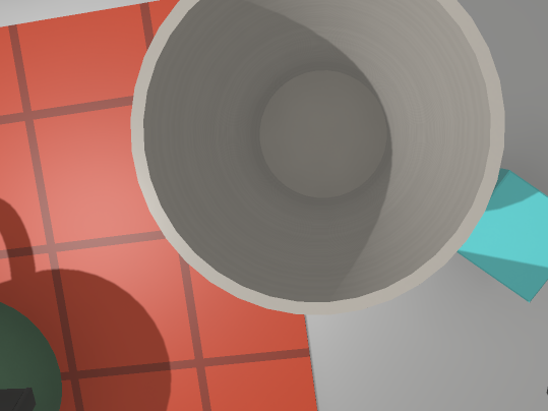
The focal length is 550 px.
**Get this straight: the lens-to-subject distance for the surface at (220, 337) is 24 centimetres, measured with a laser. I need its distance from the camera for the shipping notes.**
24 centimetres

